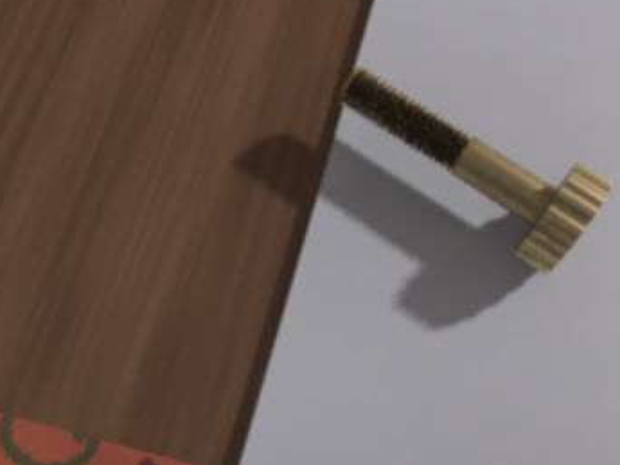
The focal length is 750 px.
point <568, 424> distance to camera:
126 millimetres.
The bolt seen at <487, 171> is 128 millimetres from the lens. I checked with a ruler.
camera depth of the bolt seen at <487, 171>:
128 millimetres.
